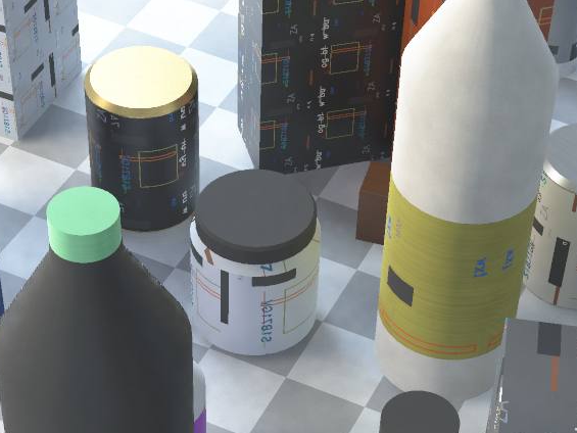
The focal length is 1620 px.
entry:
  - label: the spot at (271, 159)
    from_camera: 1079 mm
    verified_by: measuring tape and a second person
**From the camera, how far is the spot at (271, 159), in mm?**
1079 mm

